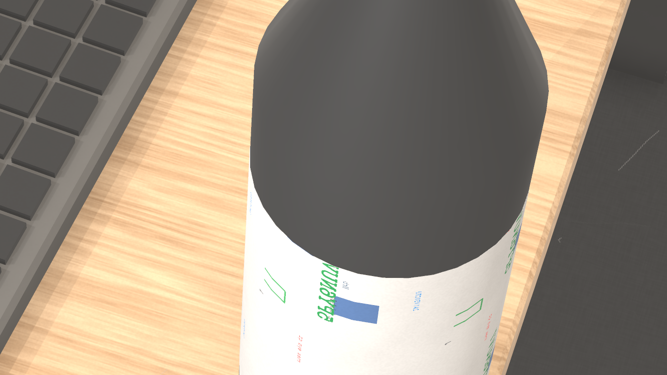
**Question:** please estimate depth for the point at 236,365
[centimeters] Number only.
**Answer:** 76.6

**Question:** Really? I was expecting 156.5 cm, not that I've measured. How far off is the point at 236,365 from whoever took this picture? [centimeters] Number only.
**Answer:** 76.6

